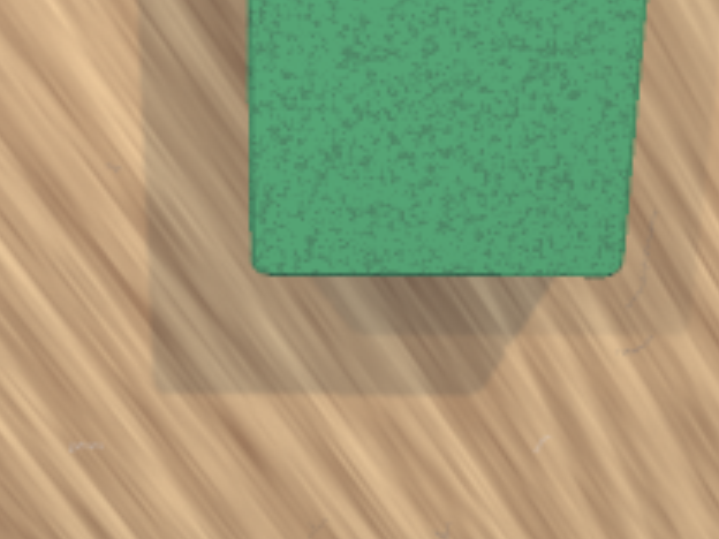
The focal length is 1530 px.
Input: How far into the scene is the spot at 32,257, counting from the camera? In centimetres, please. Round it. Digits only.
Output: 29
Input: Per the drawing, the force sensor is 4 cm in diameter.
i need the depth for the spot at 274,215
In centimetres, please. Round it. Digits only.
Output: 26
